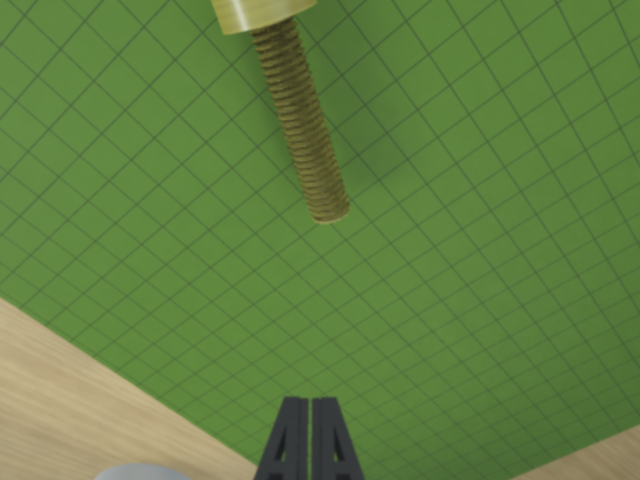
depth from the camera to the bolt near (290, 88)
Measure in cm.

19.4 centimeters

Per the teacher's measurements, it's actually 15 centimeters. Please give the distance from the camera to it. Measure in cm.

15 centimeters

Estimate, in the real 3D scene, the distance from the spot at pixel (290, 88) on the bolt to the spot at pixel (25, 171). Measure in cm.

11.1 centimeters

